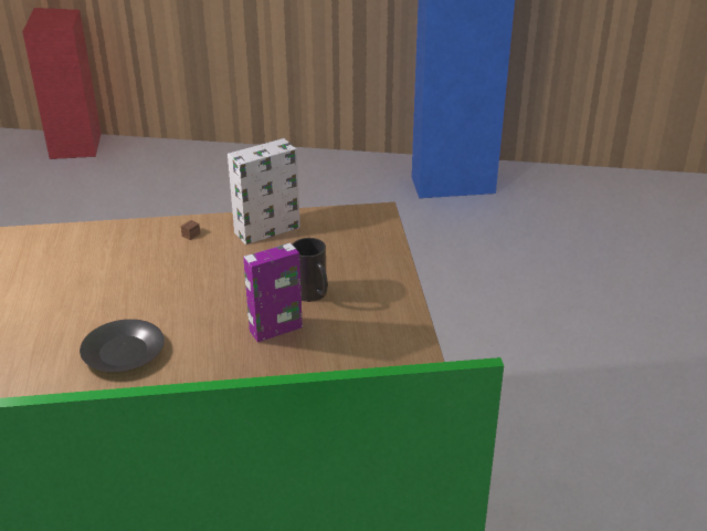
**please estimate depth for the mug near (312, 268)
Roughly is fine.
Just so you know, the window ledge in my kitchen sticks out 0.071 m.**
1.9 m

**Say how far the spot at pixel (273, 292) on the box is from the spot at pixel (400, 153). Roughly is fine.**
2.7 m

